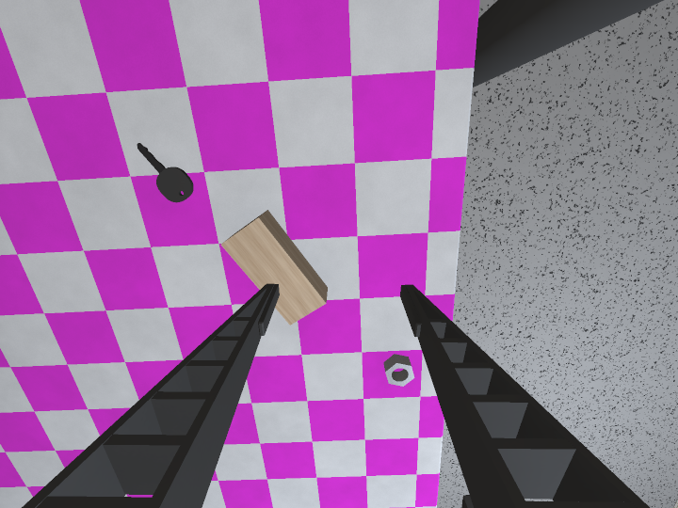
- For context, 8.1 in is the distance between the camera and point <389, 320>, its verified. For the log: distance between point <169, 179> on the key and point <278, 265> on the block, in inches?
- about 3.2 in
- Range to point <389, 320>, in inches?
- 8.1 in
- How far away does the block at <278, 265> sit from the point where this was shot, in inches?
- about 6.7 in
